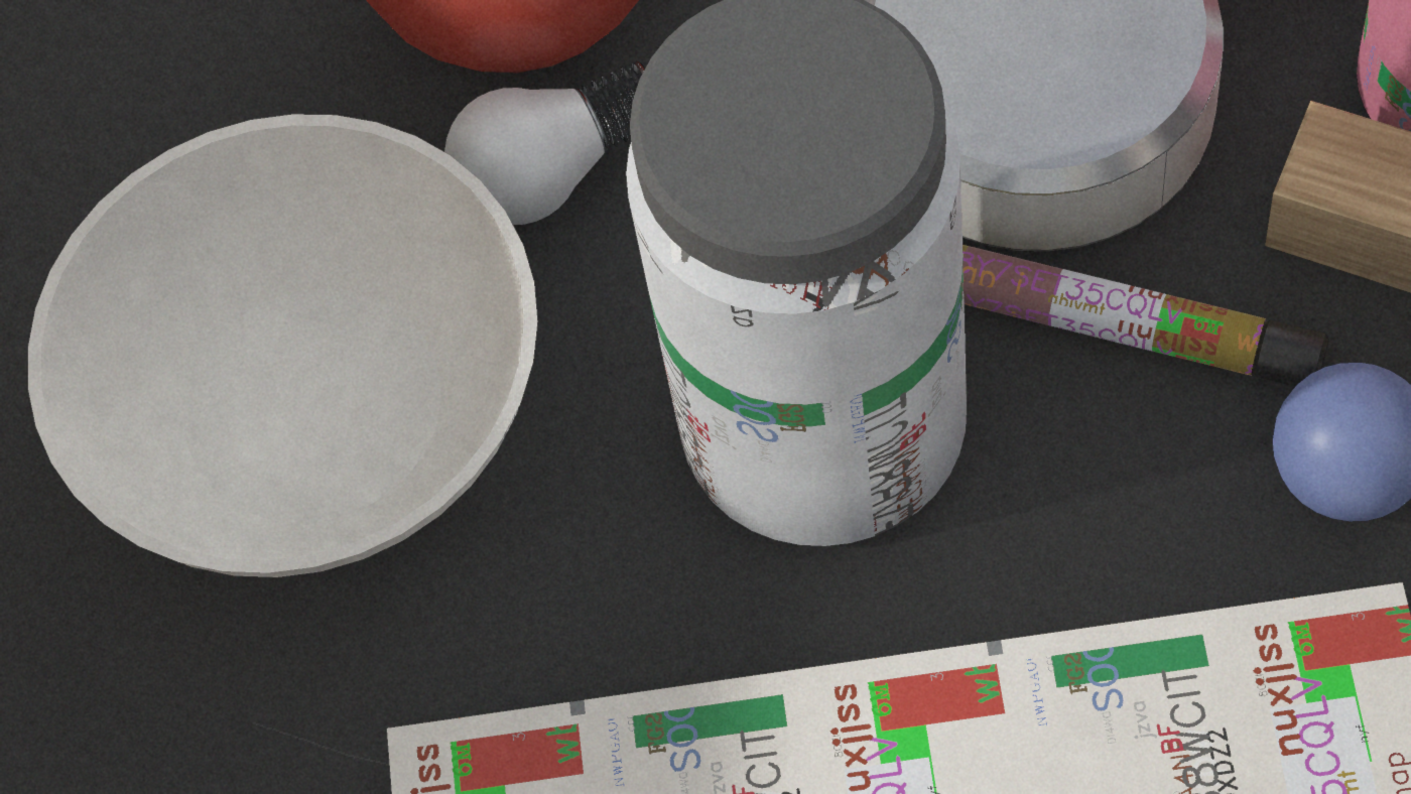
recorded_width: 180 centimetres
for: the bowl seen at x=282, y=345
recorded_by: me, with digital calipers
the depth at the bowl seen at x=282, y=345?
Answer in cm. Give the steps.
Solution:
180 centimetres can't be right, so I'll go by the picture.
Physical size ~ 11.5 cm
Endpoints: (28, 346), (534, 346)
Apparent size = 534 - 28 = 506 px
Focal length ~ 3100 px
Depth = focal length * physical size / apparent size = 3100 * 11.5 / 506 = 70.5 cm
